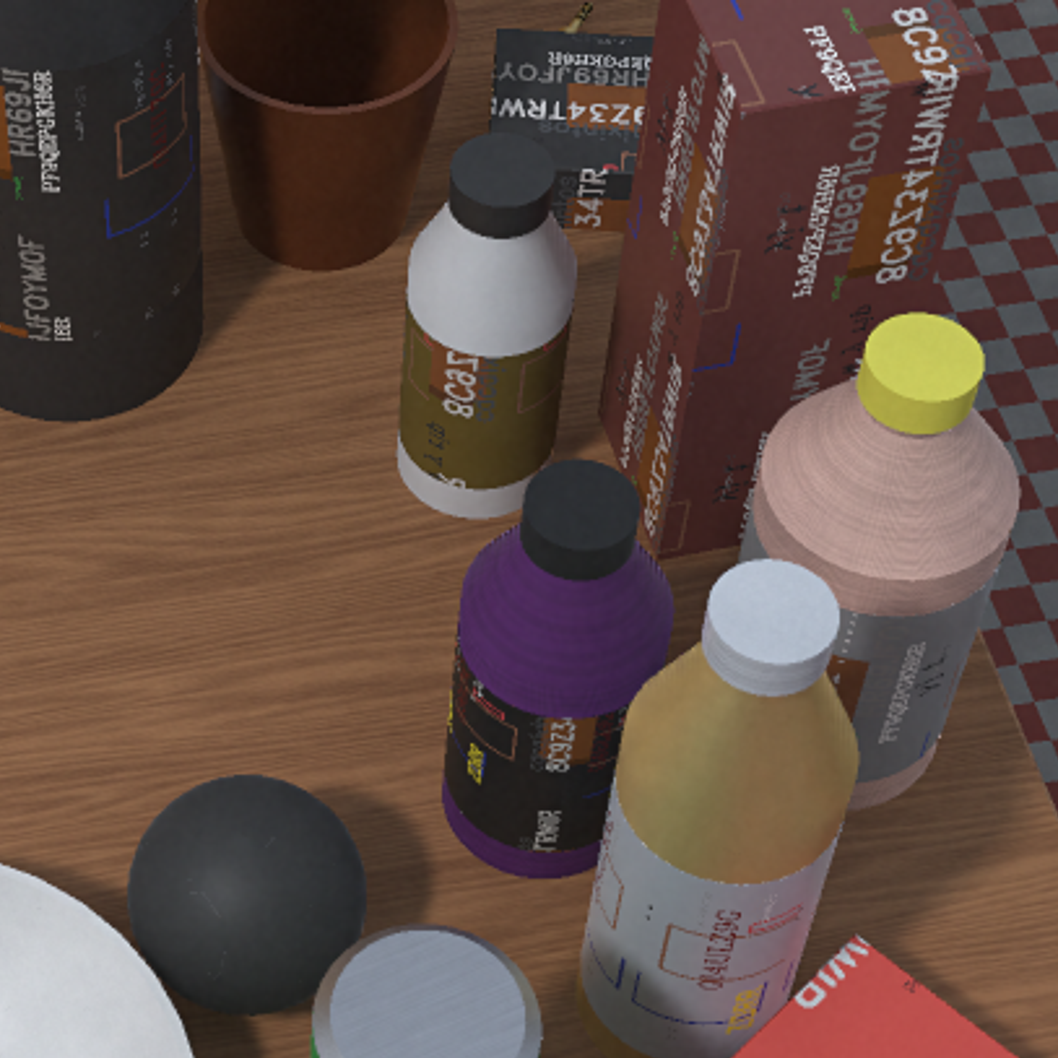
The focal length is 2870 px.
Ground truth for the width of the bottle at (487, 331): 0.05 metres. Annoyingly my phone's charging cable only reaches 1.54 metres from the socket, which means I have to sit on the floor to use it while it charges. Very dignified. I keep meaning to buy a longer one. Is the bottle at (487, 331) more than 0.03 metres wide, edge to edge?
yes
